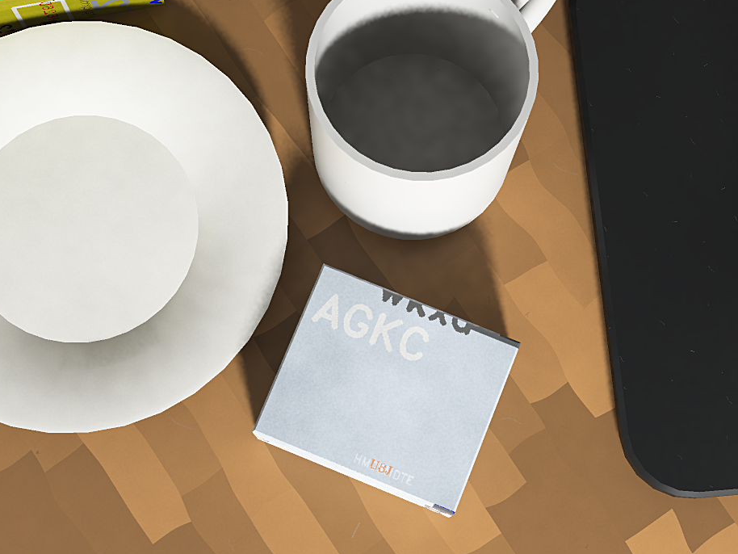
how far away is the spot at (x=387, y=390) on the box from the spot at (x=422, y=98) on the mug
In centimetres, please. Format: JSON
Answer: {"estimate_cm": 12.3}
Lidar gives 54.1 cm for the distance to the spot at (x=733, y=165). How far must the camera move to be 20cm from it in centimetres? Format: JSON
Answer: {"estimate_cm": 34.1}
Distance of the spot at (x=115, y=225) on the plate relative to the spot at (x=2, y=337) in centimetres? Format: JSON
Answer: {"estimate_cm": 6.1}
